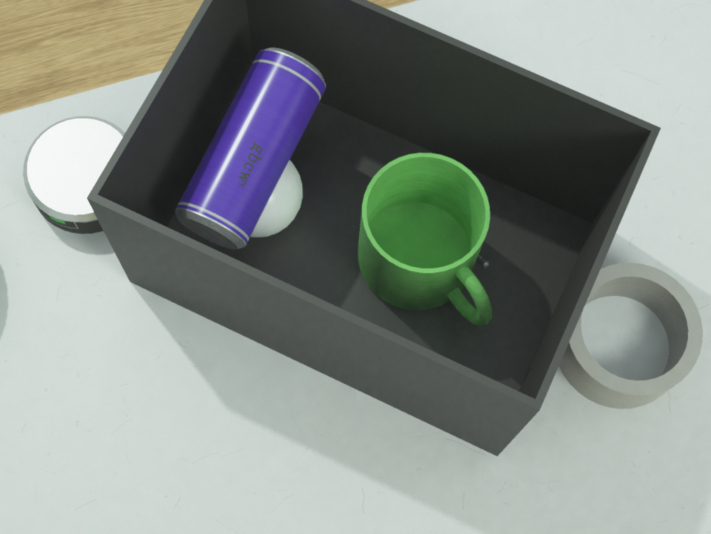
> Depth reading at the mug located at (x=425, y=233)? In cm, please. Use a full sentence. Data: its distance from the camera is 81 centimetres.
The z-distance from the camera to the mug located at (x=425, y=233) is 81 cm.
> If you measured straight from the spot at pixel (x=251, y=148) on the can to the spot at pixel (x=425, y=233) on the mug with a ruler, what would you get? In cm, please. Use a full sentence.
The segment joining the spot at pixel (x=251, y=148) on the can and the spot at pixel (x=425, y=233) on the mug has a length of 15.5 cm.
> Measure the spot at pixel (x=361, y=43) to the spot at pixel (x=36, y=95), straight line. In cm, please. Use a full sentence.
A string stretched from the spot at pixel (x=361, y=43) to the spot at pixel (x=36, y=95) would measure 114.2 cm.
